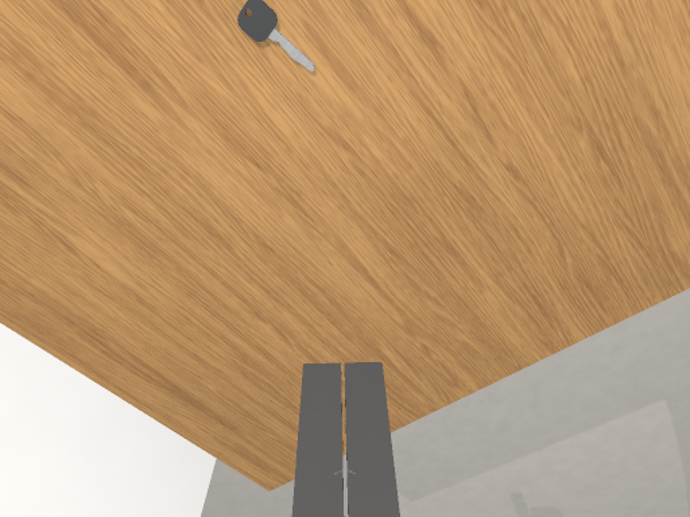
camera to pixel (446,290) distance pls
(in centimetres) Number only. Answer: 38.3
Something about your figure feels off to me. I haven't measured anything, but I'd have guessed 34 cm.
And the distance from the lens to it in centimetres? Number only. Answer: 38.3
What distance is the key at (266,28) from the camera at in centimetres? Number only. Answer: 27.3
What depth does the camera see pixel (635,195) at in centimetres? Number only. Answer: 33.4
